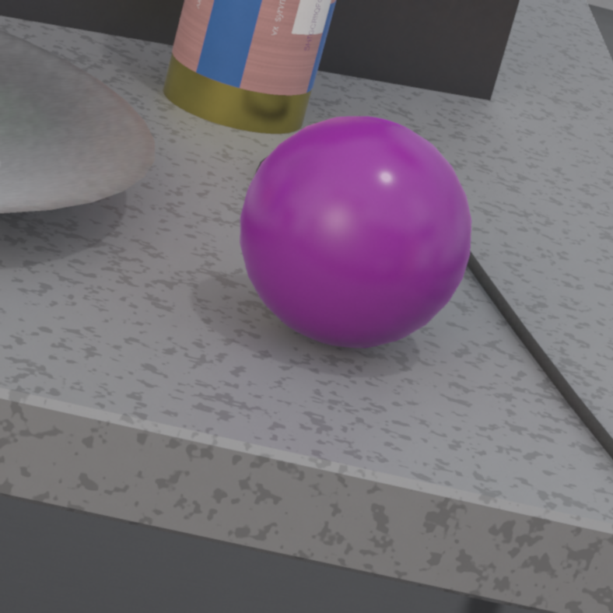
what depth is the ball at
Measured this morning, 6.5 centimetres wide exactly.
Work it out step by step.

Actual size ≈ 6.5 cm (your figure)
Opposite edges: (273, 313), (436, 150)
Apparent size = √((436 − 273)² + (313 − 150)²) = 231 px
Focal length ≈ 2580 px
Depth = focal length × actual size / apparent size = 2580 × 6.5 / 231 = 72.6 cm
